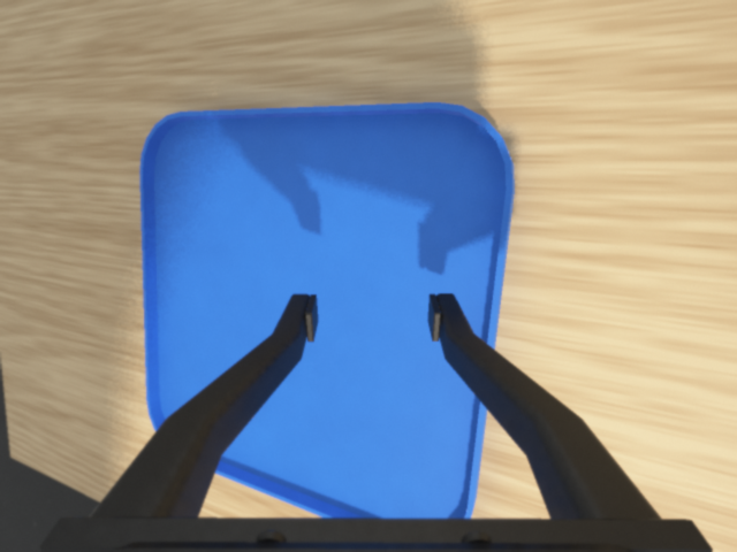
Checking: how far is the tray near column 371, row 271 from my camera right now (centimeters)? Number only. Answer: 19.6
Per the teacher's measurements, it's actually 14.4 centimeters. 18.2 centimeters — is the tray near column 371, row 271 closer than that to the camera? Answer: Yes
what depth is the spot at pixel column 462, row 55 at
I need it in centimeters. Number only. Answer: 12.5
